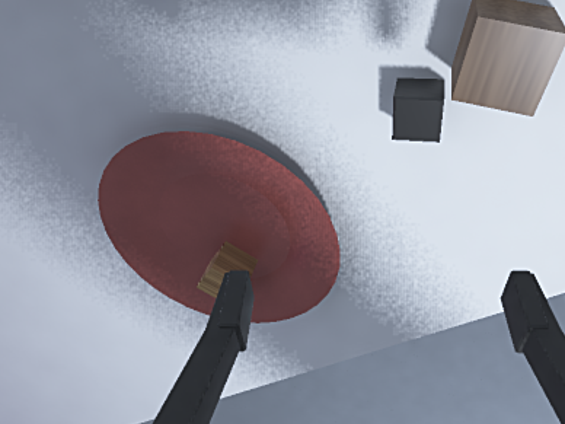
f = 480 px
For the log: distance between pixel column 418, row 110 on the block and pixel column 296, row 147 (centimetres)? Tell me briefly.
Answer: Estimated: 8.1 cm.
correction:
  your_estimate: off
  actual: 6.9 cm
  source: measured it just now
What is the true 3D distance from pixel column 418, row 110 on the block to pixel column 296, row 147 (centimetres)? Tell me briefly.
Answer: Straight line: 6.9 cm.
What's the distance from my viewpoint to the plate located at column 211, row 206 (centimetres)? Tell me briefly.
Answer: 26.9 cm.
